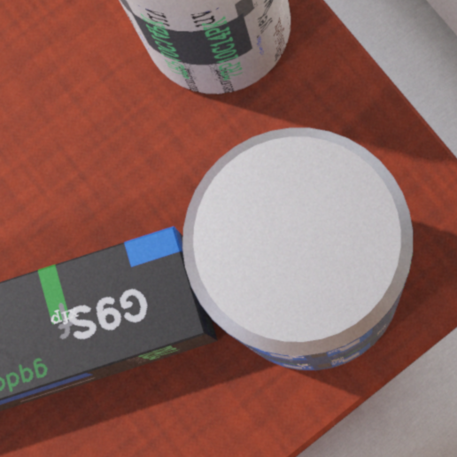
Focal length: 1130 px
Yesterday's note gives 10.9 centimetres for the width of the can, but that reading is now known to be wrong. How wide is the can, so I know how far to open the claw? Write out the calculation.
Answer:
Depth: about 36.0 cm
Endpoints: (189, 205), (403, 285)
Size in pixels = sqrt((403 - 189)^2 + (285 - 205)^2) = 228 px
True size = depth * size in pixels / focal length = 36.0 * 228 / 1130 = 7.3 cm
